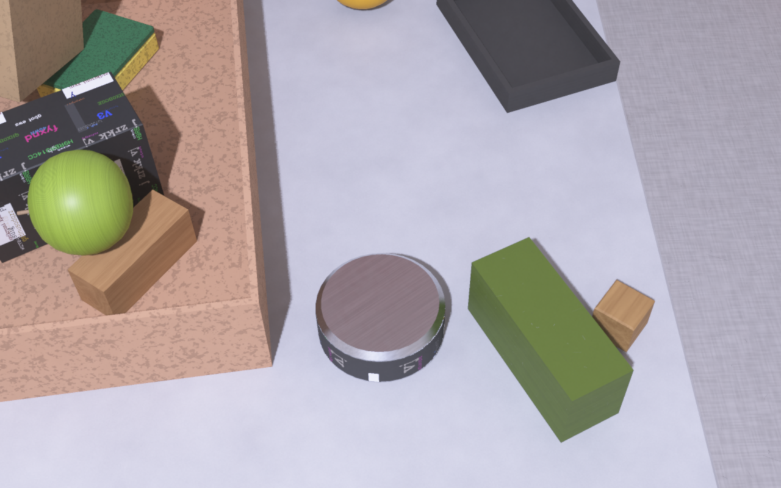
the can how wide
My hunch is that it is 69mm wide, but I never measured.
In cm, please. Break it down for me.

Depth ≈ 63.9 cm
Endpoints: (316, 317), (444, 317)
Span in the image = 444 - 316 = 128 px
Focal length ≈ 990 px
Actual span = depth · span in the image / focal length = 63.9 · 128 / 990 = 8.3 cm
